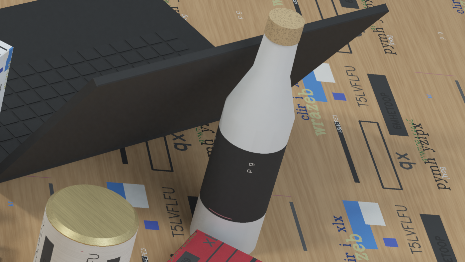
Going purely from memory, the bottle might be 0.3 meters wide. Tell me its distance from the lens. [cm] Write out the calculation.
Actual size ≈ 5.9 cm
Edge pixels: (221, 117), (288, 137)
Size in pixels = √((288 − 221)² + (137 − 117)²) = 70 px
Focal length ≈ 2030 px
Distance from the camera = focal length × actual size ÷ size in pixels = 2030 × 5.9 ÷ 70 = 171.1 cm
